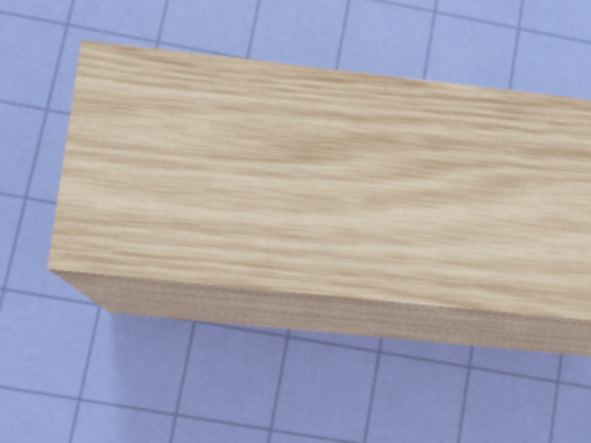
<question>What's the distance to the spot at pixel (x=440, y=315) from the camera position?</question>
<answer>The distance from the camera to the spot at pixel (x=440, y=315) is 25.7cm.</answer>
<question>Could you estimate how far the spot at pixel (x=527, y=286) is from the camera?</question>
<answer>The distance between the lens and the spot at pixel (x=527, y=286) is 24.1cm.</answer>
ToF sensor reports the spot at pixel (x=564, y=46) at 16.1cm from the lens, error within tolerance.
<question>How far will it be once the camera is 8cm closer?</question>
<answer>That would be 8.1cm.</answer>
